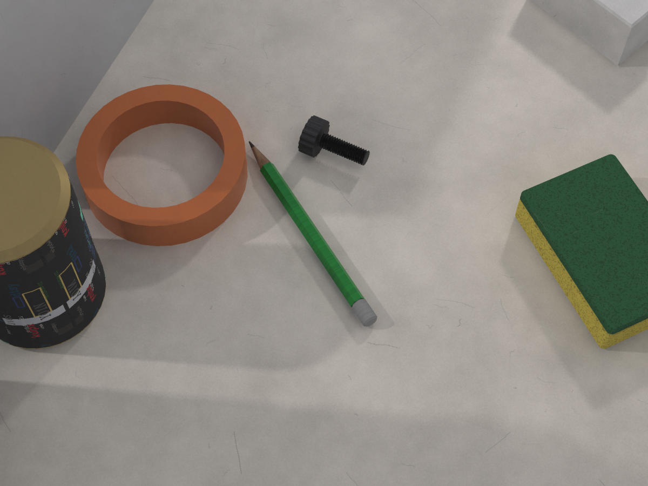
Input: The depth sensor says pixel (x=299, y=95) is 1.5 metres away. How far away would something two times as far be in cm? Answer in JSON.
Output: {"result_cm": 300}
